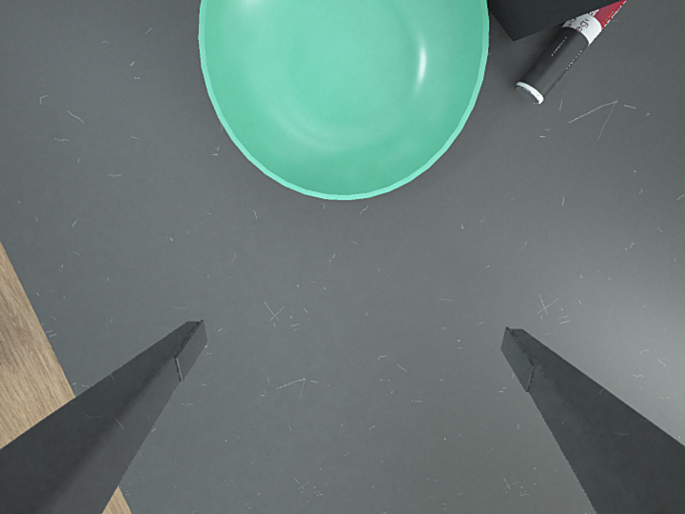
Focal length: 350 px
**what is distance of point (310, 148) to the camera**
23 centimeters.

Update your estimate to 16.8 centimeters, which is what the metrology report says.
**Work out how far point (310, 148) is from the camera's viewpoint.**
16.8 centimeters.

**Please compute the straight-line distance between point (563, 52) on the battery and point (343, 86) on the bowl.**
9.1 centimeters.

